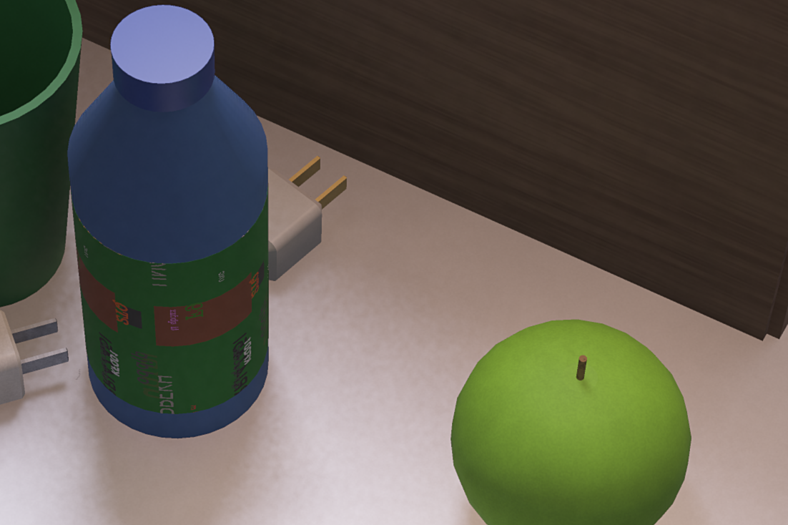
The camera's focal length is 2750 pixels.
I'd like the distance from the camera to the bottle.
82.1 cm.
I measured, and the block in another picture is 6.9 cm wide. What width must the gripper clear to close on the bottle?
6 cm.
